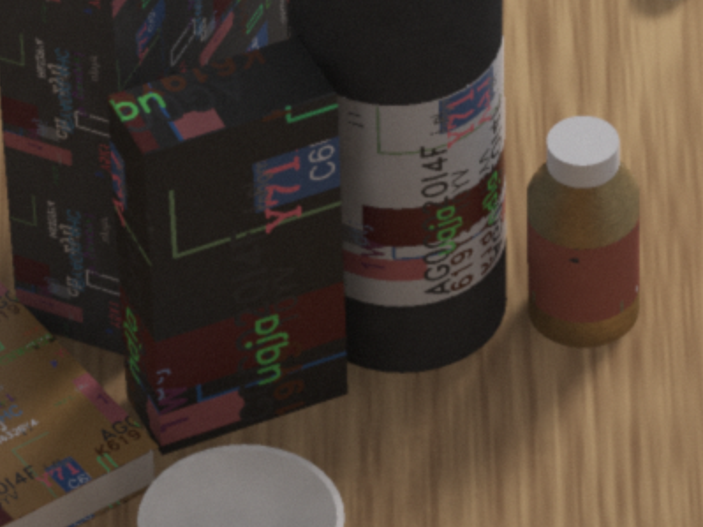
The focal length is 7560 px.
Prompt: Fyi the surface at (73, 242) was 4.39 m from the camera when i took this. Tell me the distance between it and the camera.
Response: 4.39 m

